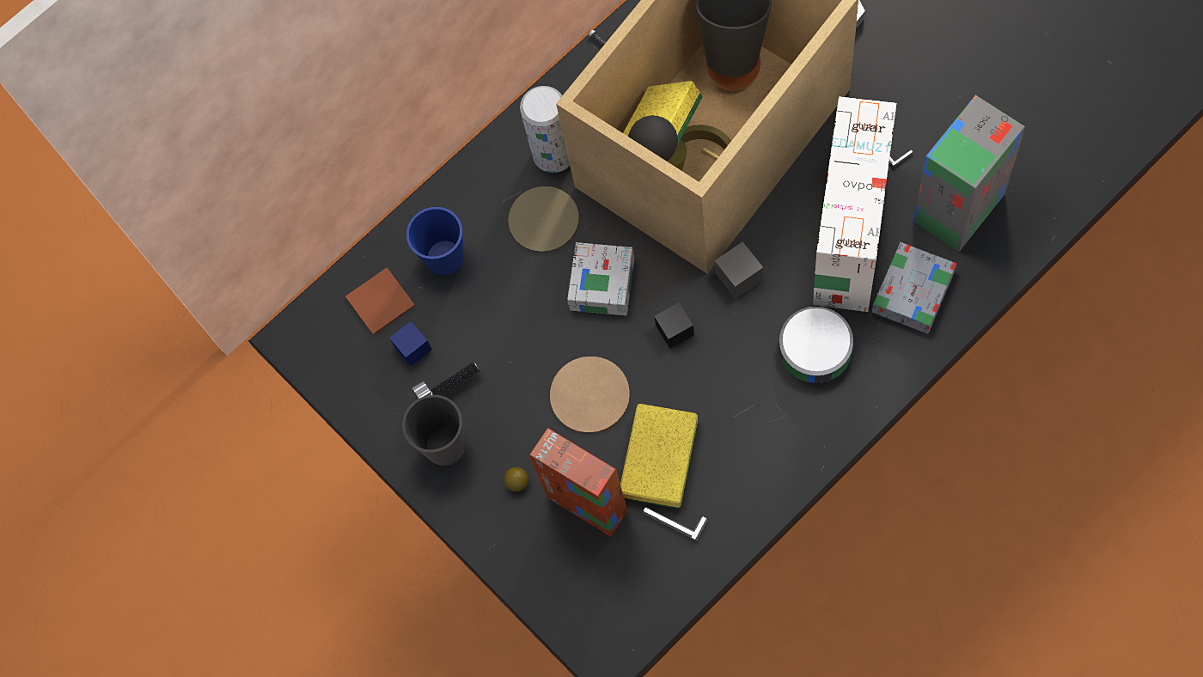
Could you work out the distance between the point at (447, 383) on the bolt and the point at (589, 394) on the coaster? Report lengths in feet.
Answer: 0.5
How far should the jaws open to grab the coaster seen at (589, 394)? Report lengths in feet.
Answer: 0.3
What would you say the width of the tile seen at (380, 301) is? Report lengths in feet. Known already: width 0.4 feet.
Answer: 0.4
